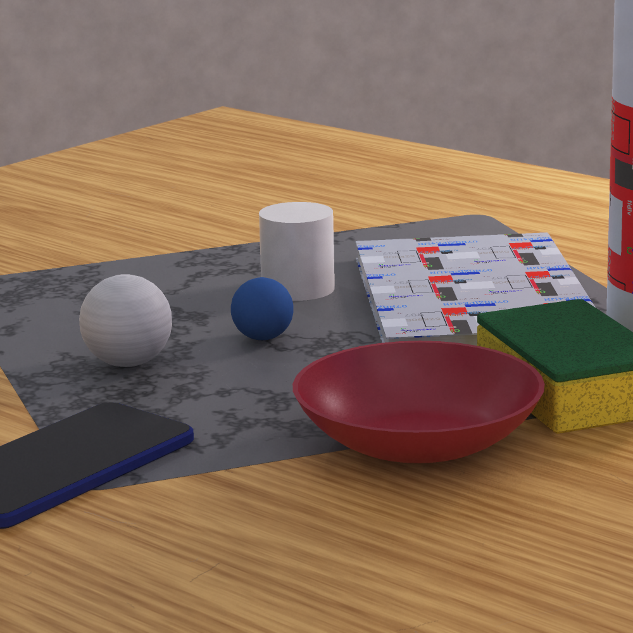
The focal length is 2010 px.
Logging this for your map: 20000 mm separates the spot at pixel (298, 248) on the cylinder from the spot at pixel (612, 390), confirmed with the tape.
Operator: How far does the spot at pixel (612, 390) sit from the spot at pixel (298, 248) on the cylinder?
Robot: I think there's been a mix-up: it looks like 291 mm, not 20000 mm.
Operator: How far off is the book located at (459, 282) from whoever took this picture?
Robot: roughly 1331 mm
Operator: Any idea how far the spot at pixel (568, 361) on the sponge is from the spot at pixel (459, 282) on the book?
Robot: roughly 219 mm
